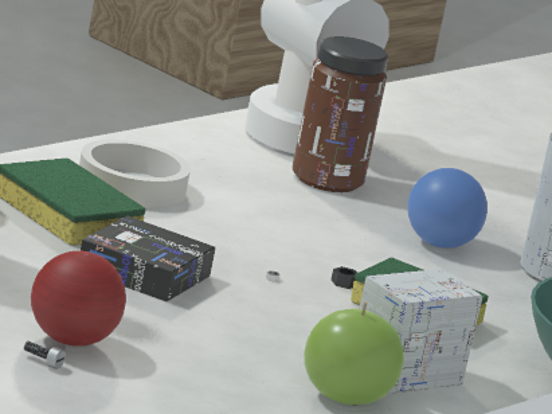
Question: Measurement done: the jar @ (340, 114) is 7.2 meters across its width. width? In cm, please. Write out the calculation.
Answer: 7.2 meters can't be right, so I'll go by the picture.
Depth ≈ 294.0 cm
Edges: (304, 106), (376, 122)
Apparent size = √((376 − 304)² + (122 − 106)²) = 74 px
Focal length ≈ 3460 px
Actual size = depth × apparent size / focal length = 294.0 × 74 / 3460 = 6.3 cm
